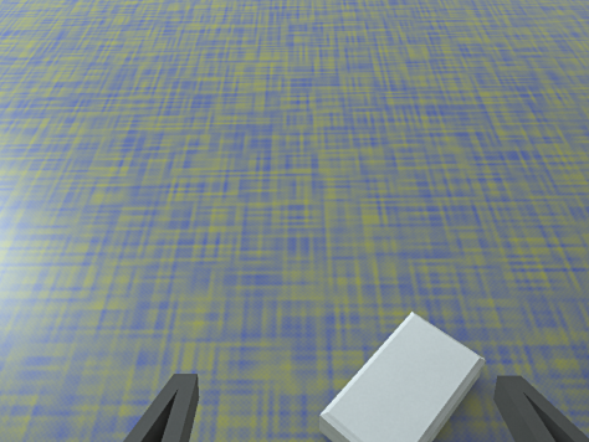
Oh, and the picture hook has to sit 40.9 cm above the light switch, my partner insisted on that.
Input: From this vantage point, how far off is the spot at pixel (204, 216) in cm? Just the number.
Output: 16.6
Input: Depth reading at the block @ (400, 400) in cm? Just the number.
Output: 11.3
